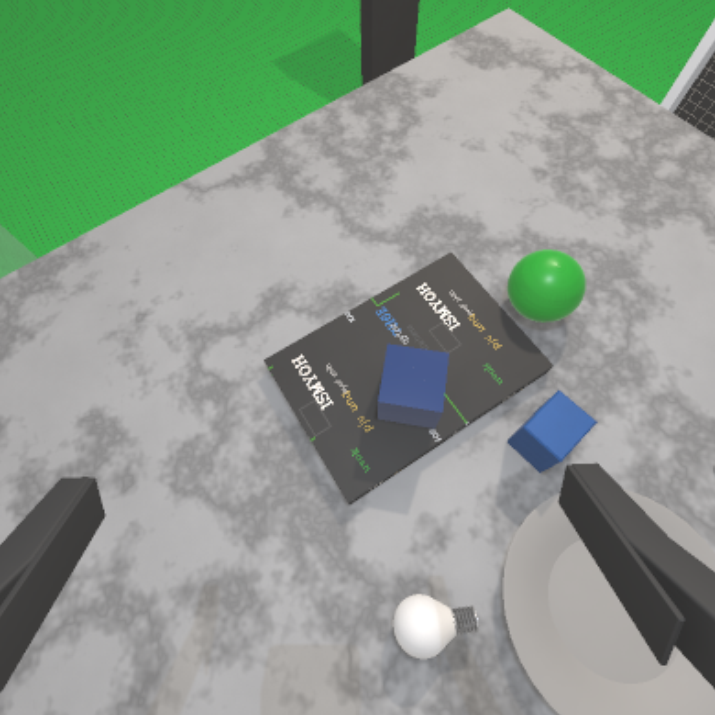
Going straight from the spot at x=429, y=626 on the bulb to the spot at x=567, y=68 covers 25.8 in.
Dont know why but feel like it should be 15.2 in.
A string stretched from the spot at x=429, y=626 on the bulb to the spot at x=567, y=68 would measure 25.8 in.
